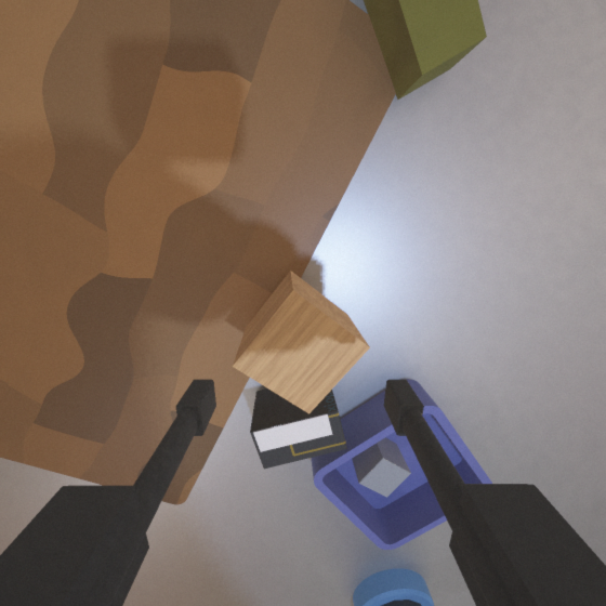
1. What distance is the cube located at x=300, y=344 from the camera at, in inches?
5.9 inches
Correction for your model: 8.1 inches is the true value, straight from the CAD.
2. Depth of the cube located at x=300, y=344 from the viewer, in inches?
8.1 inches
